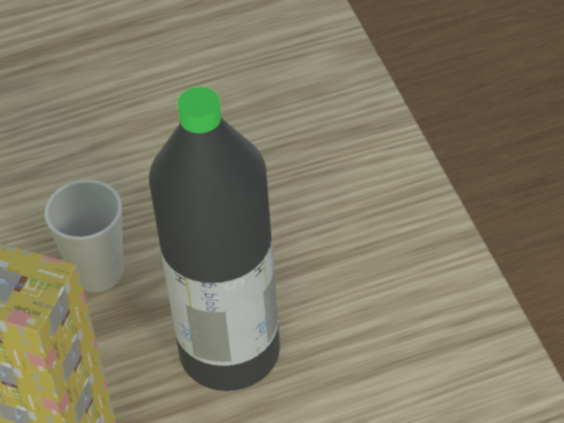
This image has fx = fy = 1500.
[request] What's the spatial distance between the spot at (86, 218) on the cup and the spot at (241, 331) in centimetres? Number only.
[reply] 21.2
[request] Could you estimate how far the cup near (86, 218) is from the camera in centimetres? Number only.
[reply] 133.3
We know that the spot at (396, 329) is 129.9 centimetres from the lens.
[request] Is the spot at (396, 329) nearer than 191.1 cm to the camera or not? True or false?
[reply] True.
